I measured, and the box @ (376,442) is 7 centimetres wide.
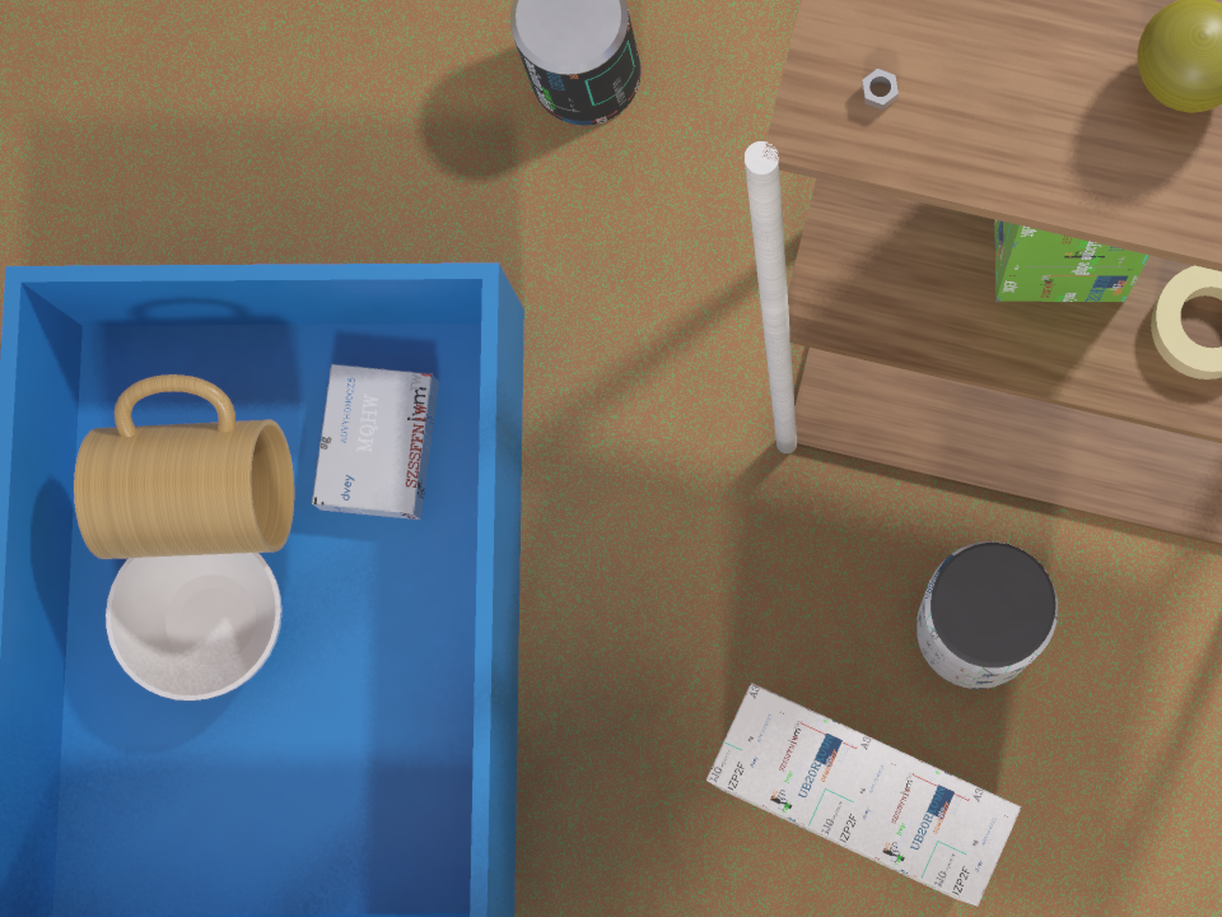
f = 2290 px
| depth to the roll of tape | 117 centimetres. |
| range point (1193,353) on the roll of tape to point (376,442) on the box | 57 centimetres. |
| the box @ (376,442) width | 7 centimetres. |
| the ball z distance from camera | 85 centimetres. |
